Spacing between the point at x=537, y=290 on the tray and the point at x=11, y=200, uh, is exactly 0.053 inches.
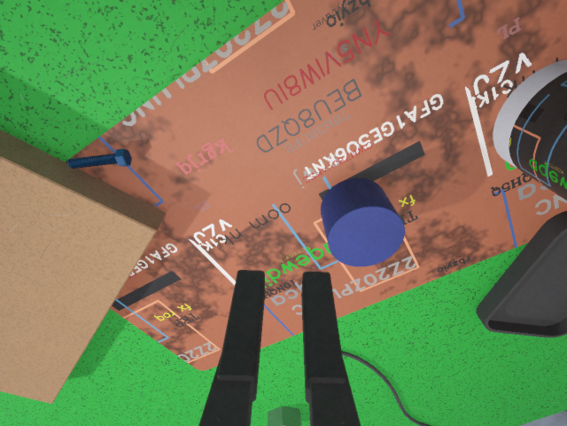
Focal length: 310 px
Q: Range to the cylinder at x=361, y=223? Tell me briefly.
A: Close to 6.8 inches.
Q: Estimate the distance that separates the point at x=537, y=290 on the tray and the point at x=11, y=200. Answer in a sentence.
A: That 0.053 inches doesn't fit this picture. I'd estimate 15.1 inches.
